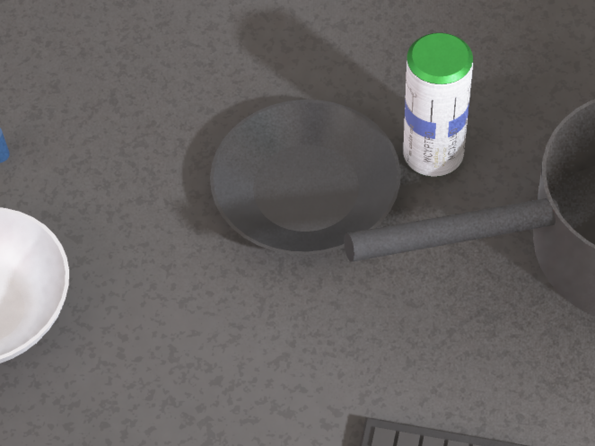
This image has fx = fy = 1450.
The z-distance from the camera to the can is 1167 millimetres.
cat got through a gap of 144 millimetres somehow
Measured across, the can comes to 51 millimetres.
